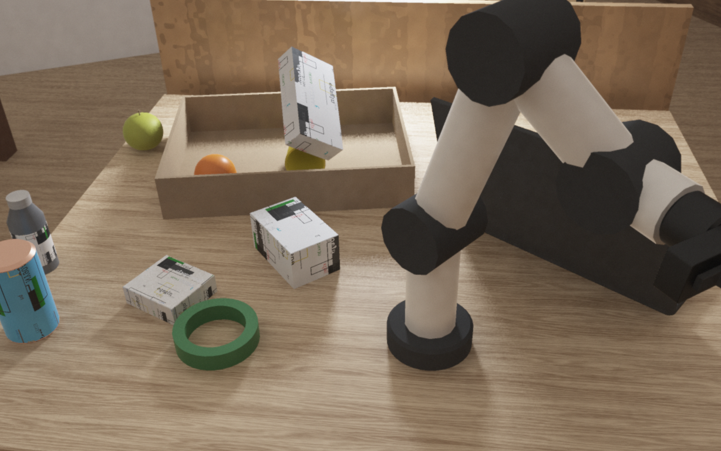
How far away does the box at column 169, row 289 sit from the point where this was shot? ~950 mm.
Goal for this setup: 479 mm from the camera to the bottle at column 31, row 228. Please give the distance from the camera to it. ~985 mm.
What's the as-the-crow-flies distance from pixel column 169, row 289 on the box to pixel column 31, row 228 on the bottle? ~217 mm.
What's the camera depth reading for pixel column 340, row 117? ~1382 mm.
